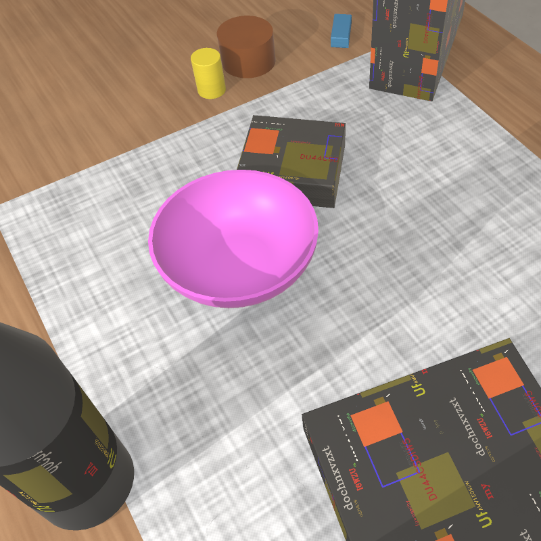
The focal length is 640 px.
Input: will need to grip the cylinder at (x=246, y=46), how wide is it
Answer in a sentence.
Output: That'd be about 2.1 inches.
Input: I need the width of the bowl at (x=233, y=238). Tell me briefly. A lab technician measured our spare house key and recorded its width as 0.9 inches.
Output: Approximately 4.9 inches.
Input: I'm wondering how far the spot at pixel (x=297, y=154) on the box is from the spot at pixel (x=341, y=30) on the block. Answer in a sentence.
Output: They're about 8.1 inches apart.
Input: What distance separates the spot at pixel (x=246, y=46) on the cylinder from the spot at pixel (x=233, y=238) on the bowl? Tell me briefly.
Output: roughly 8.5 inches
